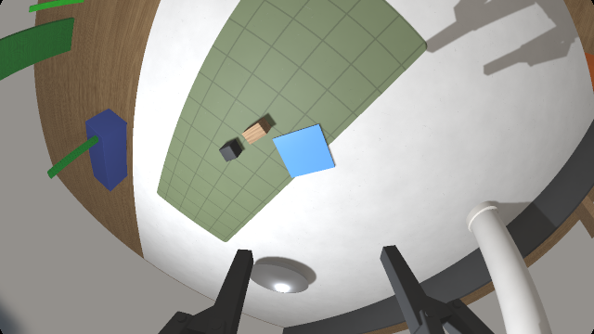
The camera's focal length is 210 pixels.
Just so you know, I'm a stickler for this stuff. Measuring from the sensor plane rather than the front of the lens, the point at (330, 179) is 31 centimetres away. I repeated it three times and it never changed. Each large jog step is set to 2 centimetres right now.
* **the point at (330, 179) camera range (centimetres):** 31
